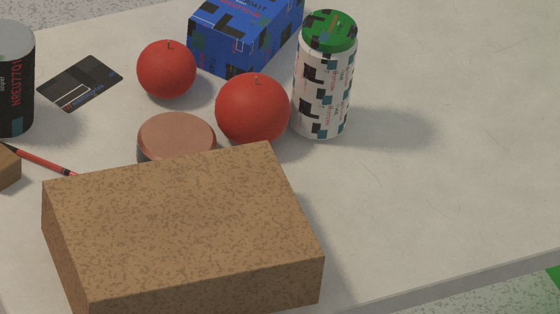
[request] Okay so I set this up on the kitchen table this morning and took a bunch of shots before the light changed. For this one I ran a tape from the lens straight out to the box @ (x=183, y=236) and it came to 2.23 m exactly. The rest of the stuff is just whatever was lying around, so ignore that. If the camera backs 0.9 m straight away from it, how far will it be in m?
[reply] That would be 3.13 m.
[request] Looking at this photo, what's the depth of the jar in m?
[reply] It's 2.38 m away.
